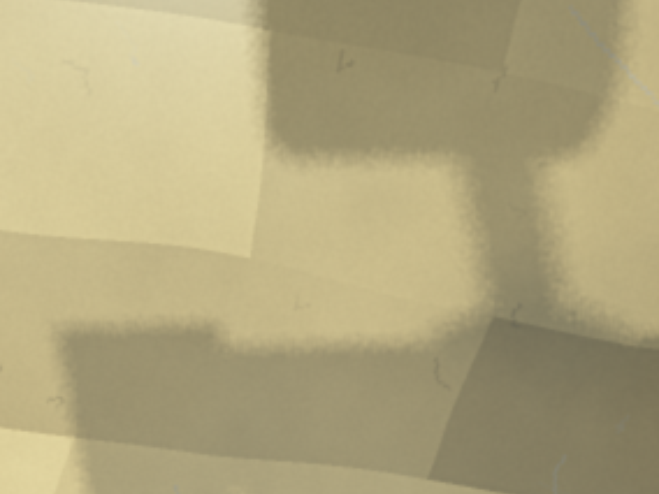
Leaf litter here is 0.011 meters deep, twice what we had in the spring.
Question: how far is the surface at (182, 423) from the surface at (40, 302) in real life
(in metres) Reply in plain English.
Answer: approx 0.039 meters

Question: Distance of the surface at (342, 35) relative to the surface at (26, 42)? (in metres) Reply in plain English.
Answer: I'd say 0.056 meters.

